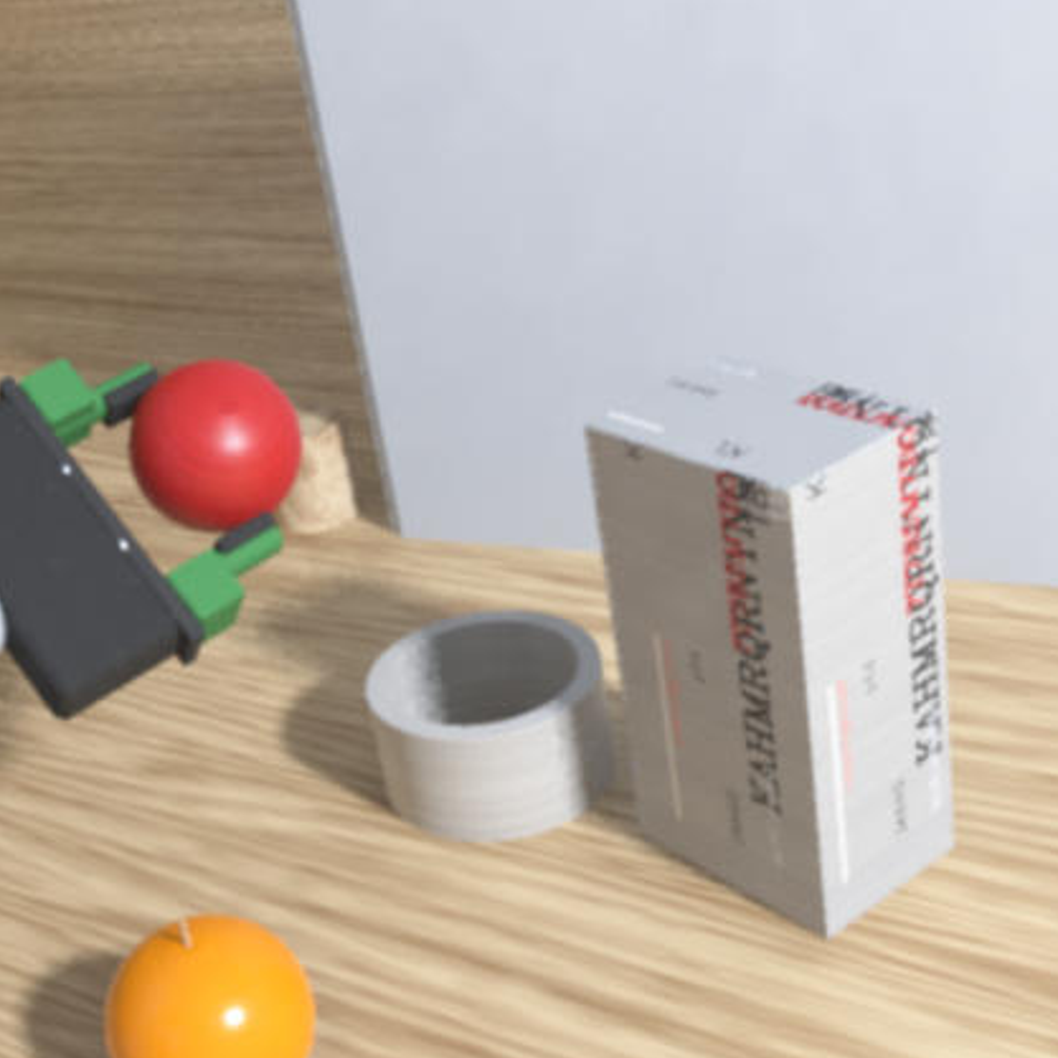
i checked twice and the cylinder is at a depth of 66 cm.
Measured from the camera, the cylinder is 66 cm away.
